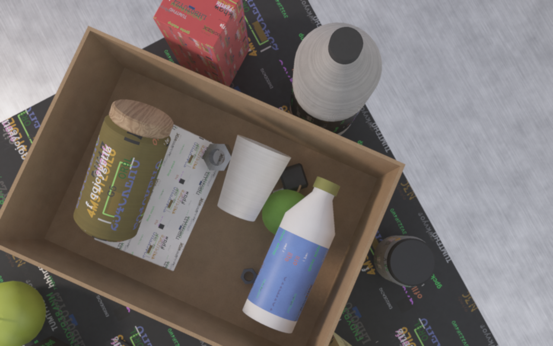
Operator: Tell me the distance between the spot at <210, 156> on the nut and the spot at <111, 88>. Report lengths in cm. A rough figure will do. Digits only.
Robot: 18
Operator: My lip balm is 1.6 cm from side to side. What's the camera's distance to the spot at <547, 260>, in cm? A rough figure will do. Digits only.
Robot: 170
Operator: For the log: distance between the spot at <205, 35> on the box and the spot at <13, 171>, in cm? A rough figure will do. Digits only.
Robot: 37
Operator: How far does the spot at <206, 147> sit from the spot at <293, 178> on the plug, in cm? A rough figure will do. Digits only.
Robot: 13
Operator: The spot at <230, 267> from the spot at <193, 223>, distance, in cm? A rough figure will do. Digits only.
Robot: 9
